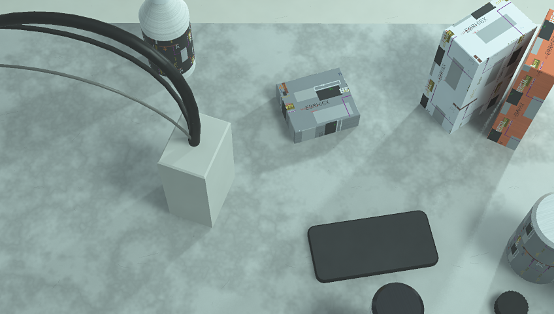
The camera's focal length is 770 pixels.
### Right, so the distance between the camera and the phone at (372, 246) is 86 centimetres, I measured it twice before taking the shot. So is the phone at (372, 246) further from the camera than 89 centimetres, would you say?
No

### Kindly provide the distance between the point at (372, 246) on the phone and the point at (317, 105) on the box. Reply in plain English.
The 3D distance between the point at (372, 246) on the phone and the point at (317, 105) on the box comes to 18.3 centimetres.

